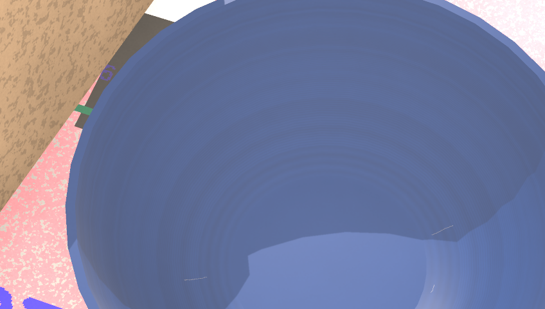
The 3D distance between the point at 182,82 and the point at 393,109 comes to 3 in.
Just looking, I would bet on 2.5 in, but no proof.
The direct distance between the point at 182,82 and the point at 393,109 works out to 3 in.
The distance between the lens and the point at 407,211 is 18.1 in.
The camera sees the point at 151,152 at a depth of 17.5 in.
